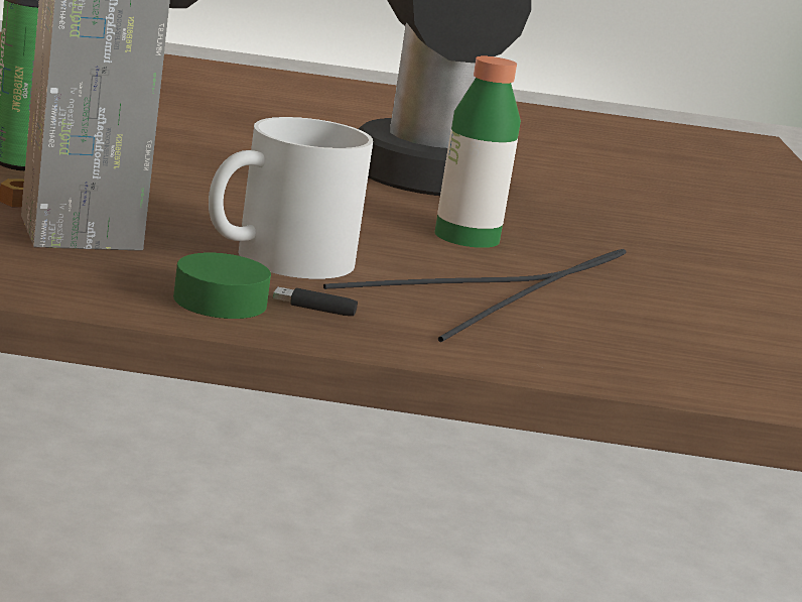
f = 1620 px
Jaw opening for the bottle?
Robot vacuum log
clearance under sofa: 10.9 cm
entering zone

4.8 cm

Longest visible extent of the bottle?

Looks like 14 cm.

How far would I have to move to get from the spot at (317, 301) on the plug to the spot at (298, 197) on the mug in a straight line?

About 8.1 cm.

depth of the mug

It's roughly 107.5 cm from the lens.

